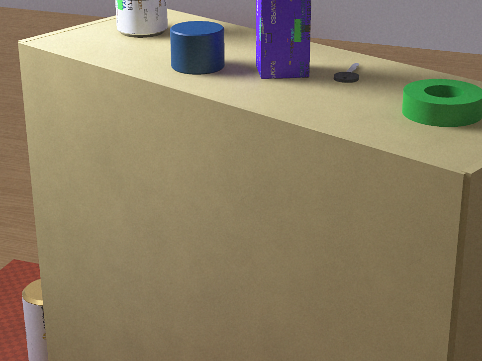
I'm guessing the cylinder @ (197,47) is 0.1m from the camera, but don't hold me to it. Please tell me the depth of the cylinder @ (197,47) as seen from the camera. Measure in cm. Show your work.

Physical size ≈ 4.9 cm
Endpoints: (171, 48), (224, 47)
Size in the image = √((224 − 171)² + (48 − 47)²) = 53 px
Focal length ≈ 1040 px
Depth = focal length × physical size ÷ size in the image = 1040 × 4.9 ÷ 53 = 96.2 cm
